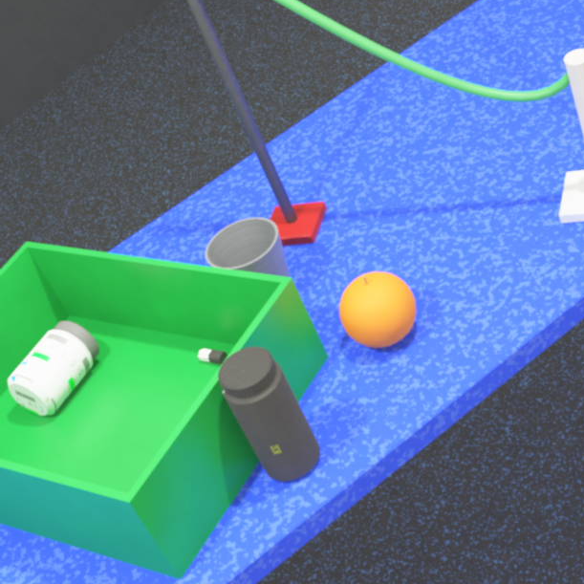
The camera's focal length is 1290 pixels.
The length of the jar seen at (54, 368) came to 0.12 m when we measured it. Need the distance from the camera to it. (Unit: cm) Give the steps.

Actual size ≈ 12.0 cm (as stated)
Edge pixels: (22, 406), (85, 330)
Apparent size = sqrt((85 - 22)^2 + (406 - 330)^2) = 99 px
Depth = focal length * actual size / apparent size = 1290 * 12.0 / 99 = 156.4 cm
